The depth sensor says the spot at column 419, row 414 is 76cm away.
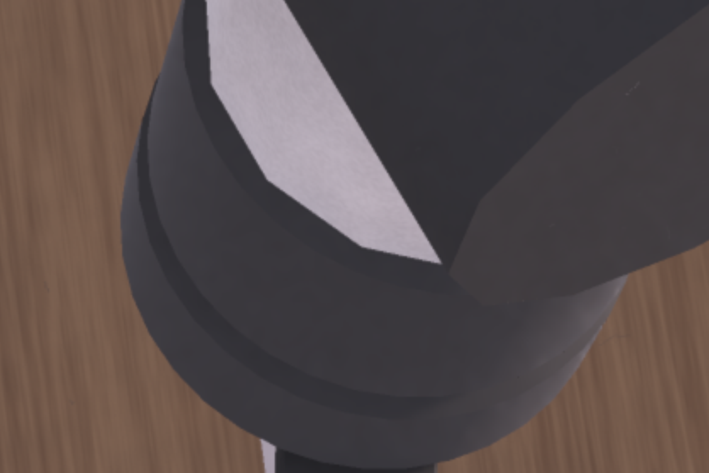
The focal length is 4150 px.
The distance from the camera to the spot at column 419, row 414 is 76cm.
